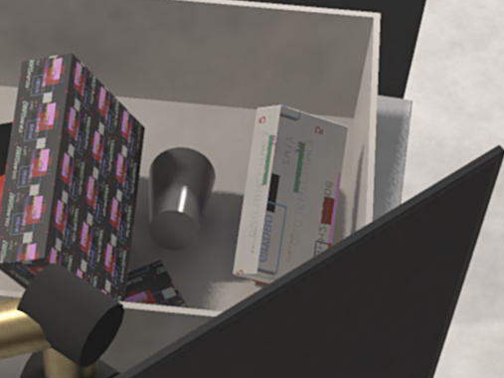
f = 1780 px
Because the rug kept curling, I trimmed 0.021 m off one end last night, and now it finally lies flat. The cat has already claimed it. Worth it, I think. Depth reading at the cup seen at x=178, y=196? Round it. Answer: 1.8 m
